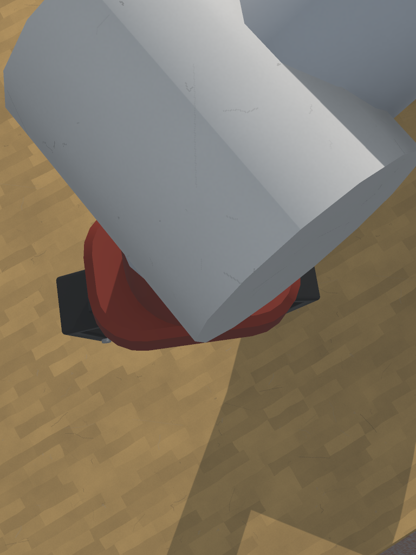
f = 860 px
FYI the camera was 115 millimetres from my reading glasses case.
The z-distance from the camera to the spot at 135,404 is 812 millimetres.
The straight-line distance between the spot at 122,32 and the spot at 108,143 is 25 millimetres.
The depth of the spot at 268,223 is 187 millimetres.
